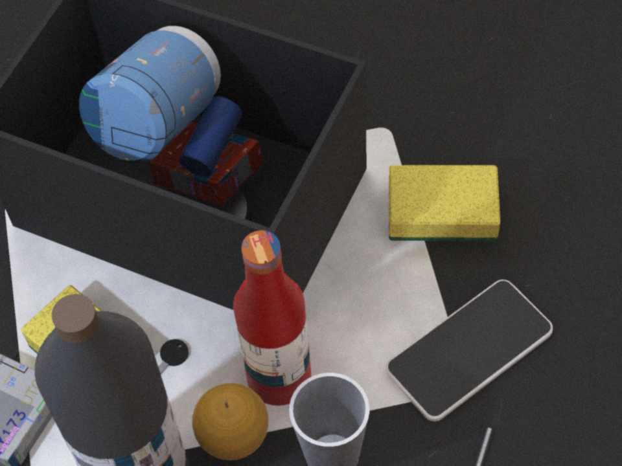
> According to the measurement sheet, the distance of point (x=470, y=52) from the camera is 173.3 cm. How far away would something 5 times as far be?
866.5 cm
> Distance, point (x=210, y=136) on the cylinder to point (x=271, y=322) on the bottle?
28.7 cm
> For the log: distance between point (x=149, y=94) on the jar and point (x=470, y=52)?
51.1 cm
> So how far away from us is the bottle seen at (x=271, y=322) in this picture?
131.7 cm
